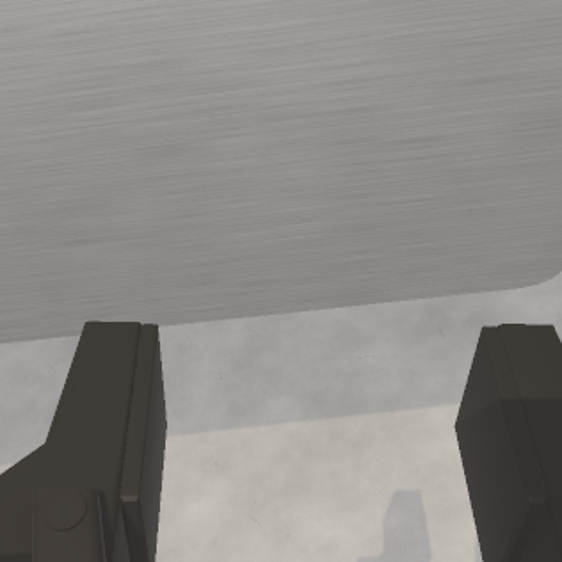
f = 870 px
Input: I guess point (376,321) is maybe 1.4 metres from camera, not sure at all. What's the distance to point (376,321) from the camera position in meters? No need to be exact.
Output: 0.7
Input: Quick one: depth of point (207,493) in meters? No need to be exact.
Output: 0.62
